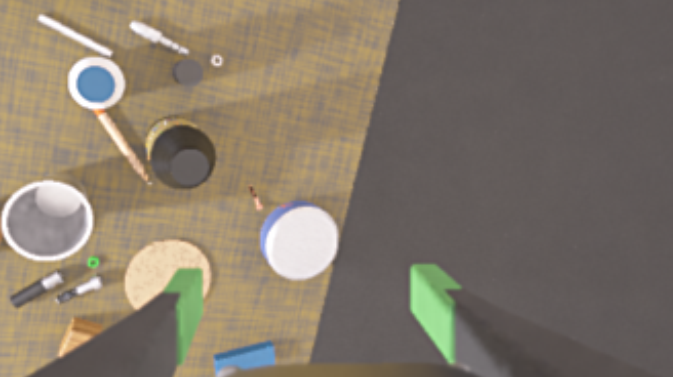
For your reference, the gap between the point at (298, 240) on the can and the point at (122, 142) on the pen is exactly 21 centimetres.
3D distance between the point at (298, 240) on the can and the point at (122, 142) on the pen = 21 centimetres
